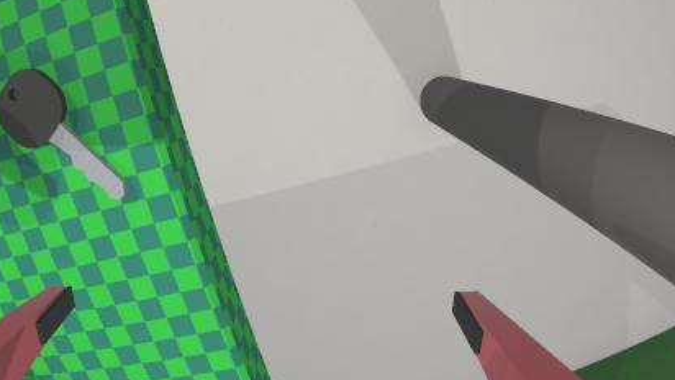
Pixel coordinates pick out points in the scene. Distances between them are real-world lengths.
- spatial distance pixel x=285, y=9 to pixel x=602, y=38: 0.62 m
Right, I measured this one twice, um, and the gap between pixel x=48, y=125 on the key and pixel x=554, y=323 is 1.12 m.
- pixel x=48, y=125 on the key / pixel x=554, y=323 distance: 1.12 m
